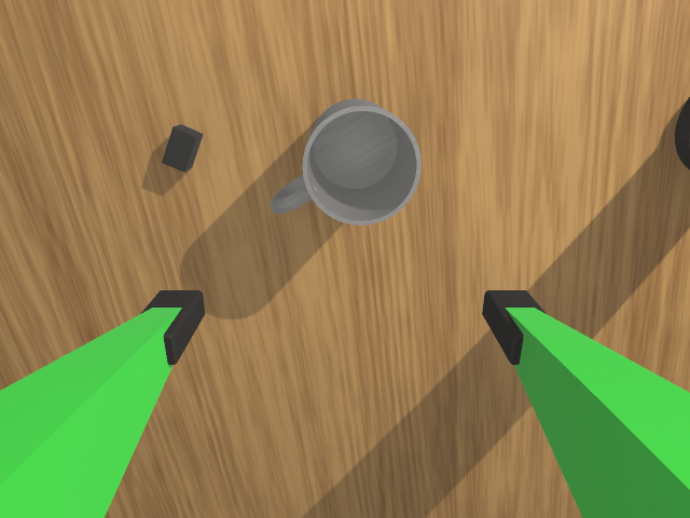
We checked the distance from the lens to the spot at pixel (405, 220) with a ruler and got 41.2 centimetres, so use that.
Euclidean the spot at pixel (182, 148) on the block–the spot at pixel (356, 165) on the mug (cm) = 13.9
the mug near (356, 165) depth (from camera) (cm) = 38.9
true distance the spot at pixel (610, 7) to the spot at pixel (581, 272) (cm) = 22
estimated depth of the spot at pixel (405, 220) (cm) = 41.2
